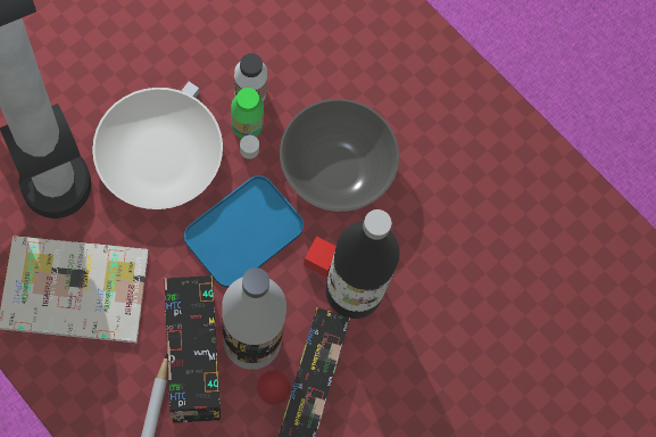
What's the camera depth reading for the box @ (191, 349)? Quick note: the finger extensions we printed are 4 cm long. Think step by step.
Actual size: about 17.8 cm
Edges: (187, 276), (195, 421)
Size in the image = sqrt((195 - 187)^2 + (421 - 276)^2) = 145 px
Focal length: about 1290 px
Depth = focal length * actual size / size in the image = 1290 * 17.8 / 145 = 158.4 cm
